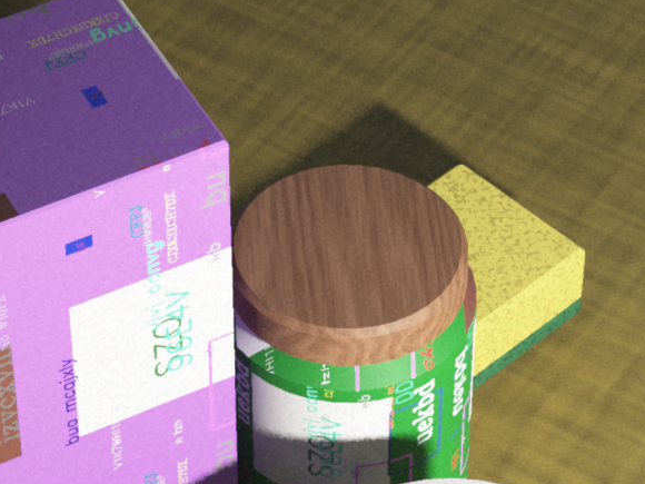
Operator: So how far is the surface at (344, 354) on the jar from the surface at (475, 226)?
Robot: around 173 mm
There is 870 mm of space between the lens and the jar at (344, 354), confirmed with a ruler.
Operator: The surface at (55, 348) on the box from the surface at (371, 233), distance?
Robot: around 112 mm
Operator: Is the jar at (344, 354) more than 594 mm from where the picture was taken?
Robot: yes
